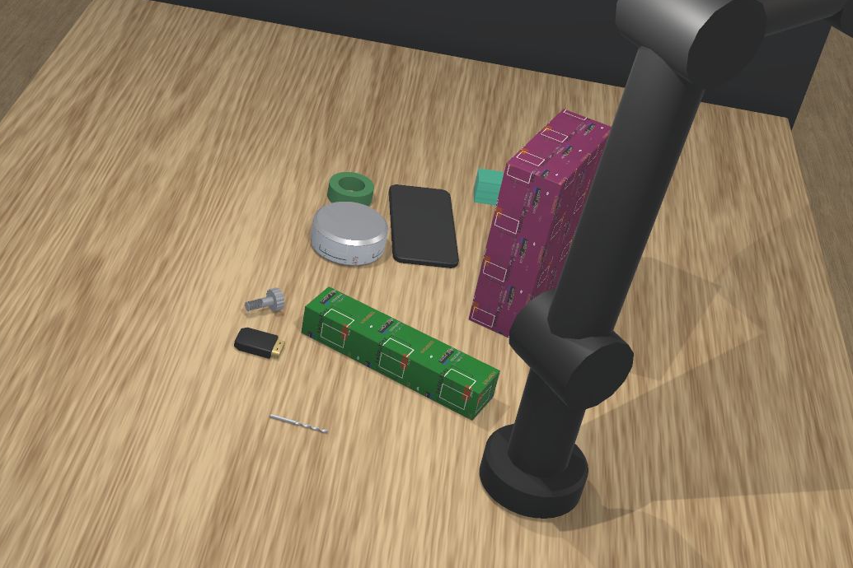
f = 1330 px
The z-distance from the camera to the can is 1.47 m.
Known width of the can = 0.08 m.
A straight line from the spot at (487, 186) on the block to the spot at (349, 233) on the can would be 0.22 m long.
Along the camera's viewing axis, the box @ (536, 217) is 1.27 m out.
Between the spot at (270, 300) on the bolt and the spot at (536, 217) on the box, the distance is 0.28 m.
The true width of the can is 0.08 m.
